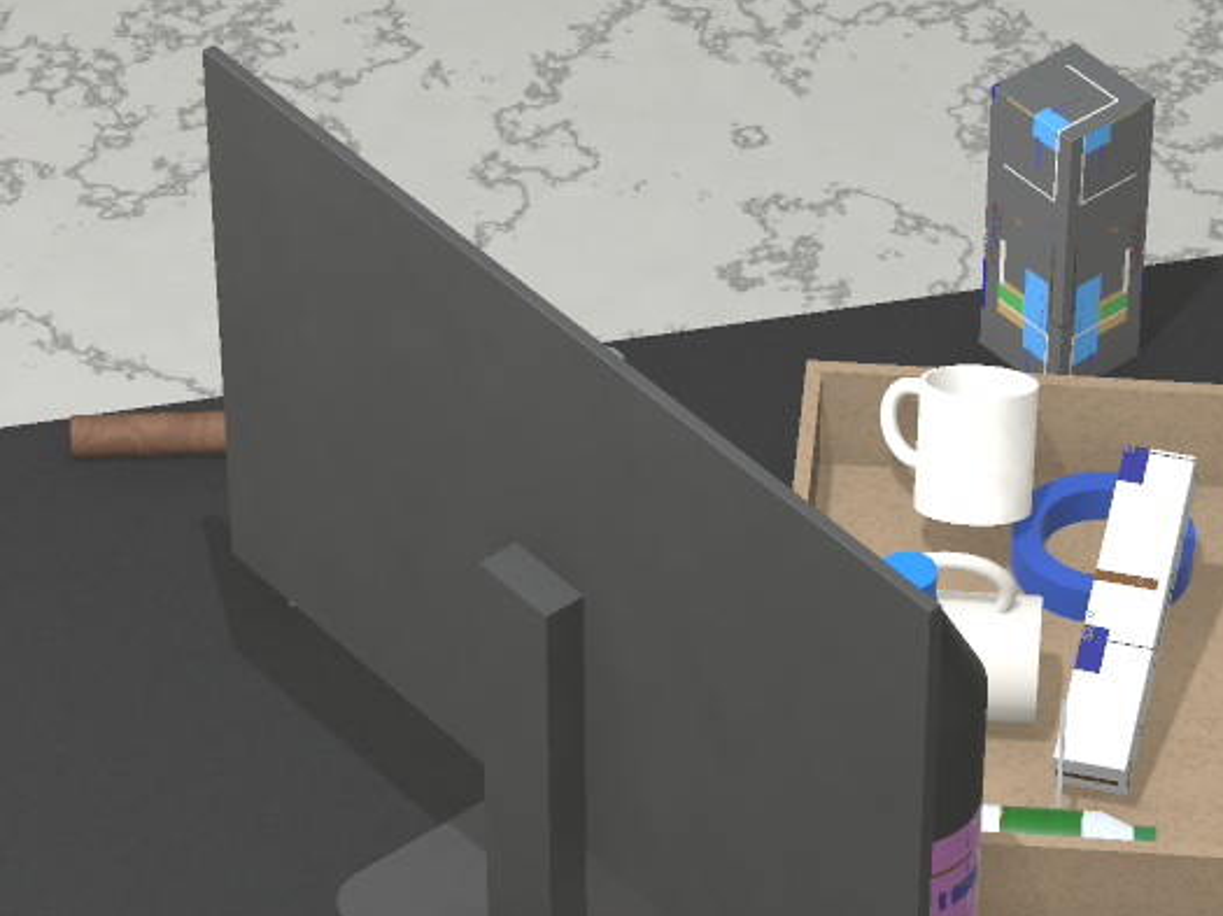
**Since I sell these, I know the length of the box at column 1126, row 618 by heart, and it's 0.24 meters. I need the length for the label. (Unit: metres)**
0.24 meters

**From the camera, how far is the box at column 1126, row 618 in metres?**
4.24 meters

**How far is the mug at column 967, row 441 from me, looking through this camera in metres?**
4.34 meters

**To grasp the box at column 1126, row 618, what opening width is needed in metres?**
0.05 meters

